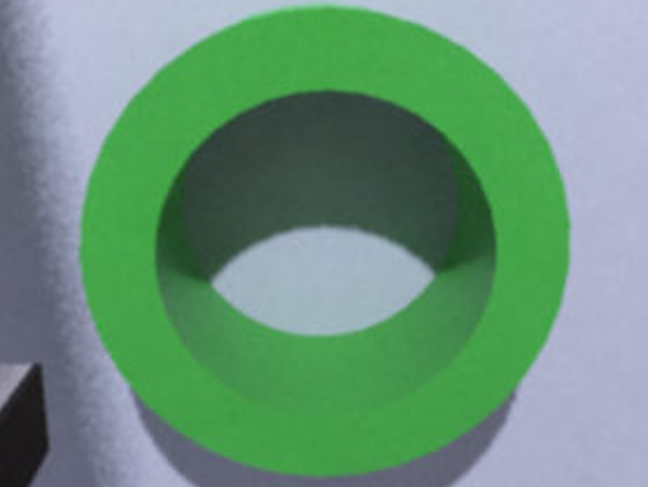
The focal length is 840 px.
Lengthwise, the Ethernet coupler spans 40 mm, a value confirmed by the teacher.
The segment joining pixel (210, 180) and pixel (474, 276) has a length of 76 mm.
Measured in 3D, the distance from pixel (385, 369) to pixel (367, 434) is 21 mm.
